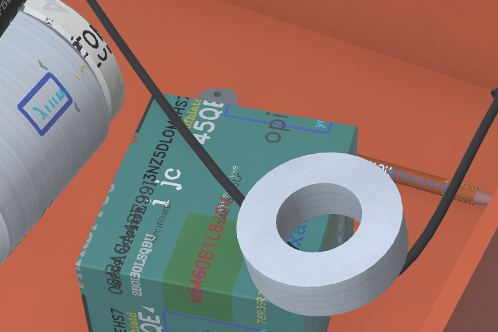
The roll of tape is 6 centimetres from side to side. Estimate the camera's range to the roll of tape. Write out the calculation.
Real size = 6.0 cm (from the question)
Endpoints: (244, 260), (403, 208)
Size in the image = sqrt((403 - 244)**2 + (260 - 208)**2) = 167 px
Focal length ~ 1320 px
Distance = focal length * real size / size in the image = 1320 * 6.0 / 167 = 47.4 cm
